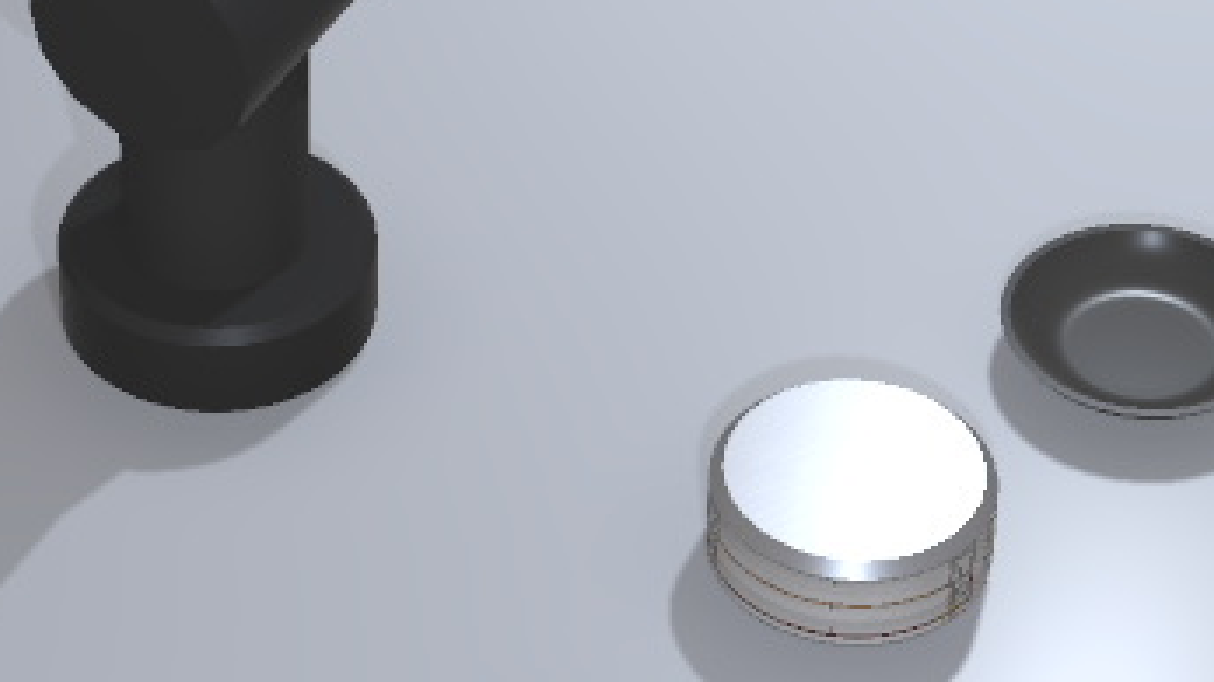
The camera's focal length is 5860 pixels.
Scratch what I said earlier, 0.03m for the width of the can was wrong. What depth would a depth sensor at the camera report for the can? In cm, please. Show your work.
Real span ≈ 8.3 cm
Edges: (708, 514), (995, 514)
Apparent span = 995 - 708 = 287 px
Depth = focal length · real span / apparent span = 5860 · 8.3 / 287 = 169.5 cm
